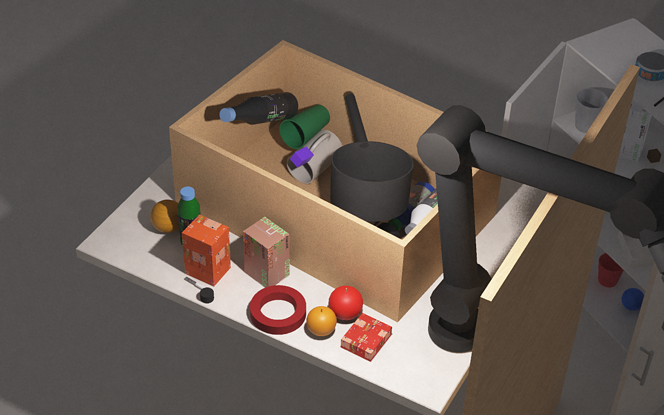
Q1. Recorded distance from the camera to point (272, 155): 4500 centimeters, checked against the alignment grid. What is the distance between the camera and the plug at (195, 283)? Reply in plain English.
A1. I'd estimate 258 centimeters.

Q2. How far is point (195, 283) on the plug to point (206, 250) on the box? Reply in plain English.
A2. About 10 centimeters, straight-line.

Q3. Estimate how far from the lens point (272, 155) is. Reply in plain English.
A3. I think there's been a mix-up: it looks like 289 centimeters, not 4500 centimeters.

